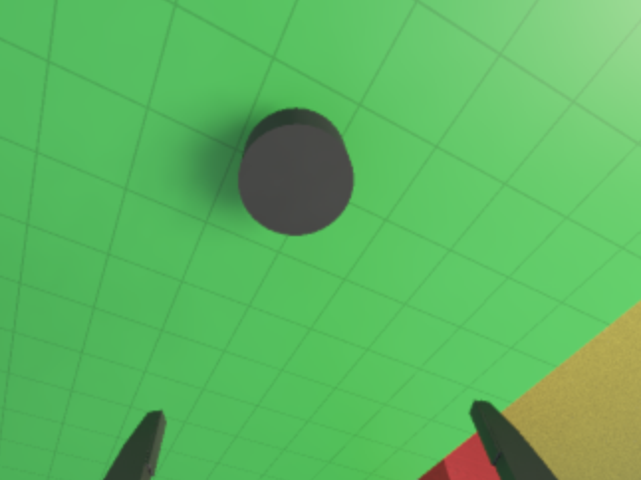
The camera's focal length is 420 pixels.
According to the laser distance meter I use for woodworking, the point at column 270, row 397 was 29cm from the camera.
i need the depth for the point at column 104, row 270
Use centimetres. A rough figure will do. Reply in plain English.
The camera is 23cm from the point at column 104, row 270.
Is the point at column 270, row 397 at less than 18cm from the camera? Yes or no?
No.
